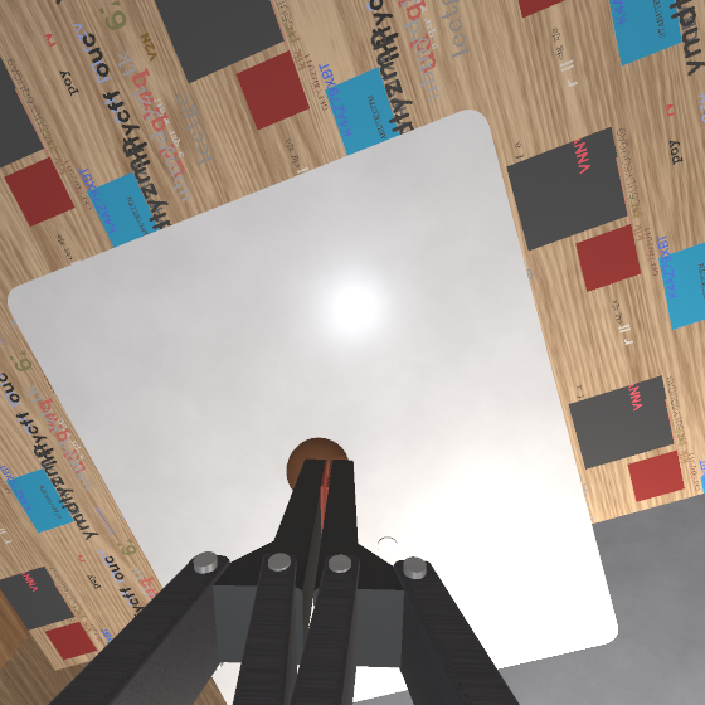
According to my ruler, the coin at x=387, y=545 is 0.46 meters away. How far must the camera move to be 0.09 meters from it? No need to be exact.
0.37 meters

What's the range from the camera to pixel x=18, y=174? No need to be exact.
0.38 meters

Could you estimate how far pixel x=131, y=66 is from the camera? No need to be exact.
0.36 meters

